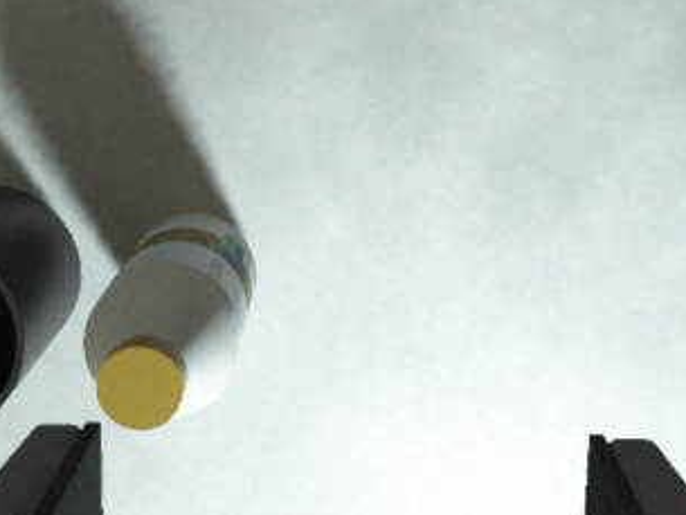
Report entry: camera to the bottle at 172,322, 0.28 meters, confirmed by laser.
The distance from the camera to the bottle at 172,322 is 0.28 meters.
